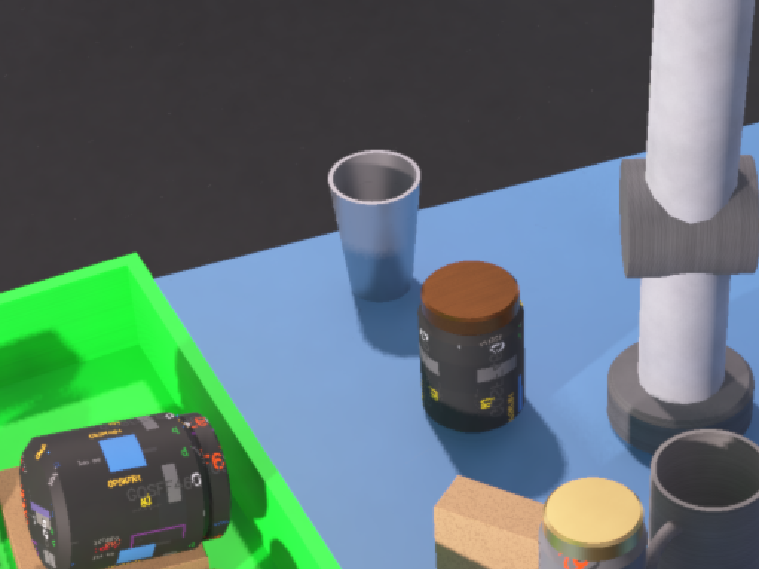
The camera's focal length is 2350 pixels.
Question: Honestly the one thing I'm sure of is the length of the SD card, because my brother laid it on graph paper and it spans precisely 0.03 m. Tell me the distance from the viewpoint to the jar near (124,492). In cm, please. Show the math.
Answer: True size: about 13.0 cm
Edge pixels: (24, 512), (226, 471)
Size in the image = sqrt((226 - 24)^2 + (512 - 471)^2) = 206 px
Distance = focal length * true size / size in the image = 2350 * 13.0 / 206 = 148.3 cm
